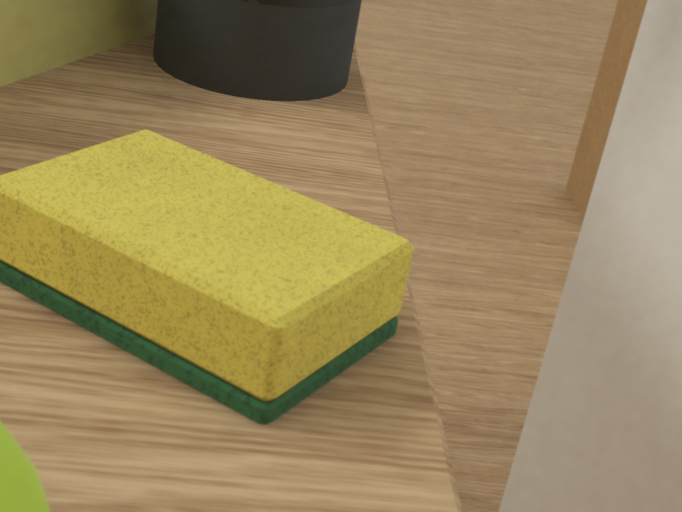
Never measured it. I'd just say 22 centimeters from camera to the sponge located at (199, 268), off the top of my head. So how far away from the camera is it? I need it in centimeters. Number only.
26
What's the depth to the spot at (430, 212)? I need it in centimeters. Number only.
223
